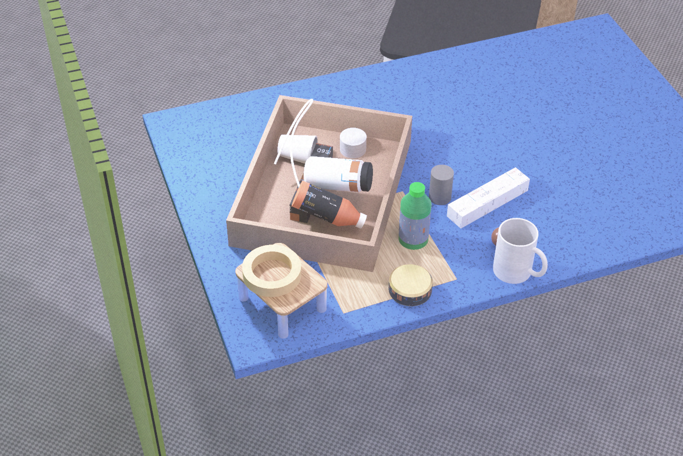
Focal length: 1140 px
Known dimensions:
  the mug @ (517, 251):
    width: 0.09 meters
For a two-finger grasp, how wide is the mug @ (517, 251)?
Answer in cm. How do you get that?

Physical span = 9.0 cm (given)
There's nothing to calculate: the width is 9.0 cm.
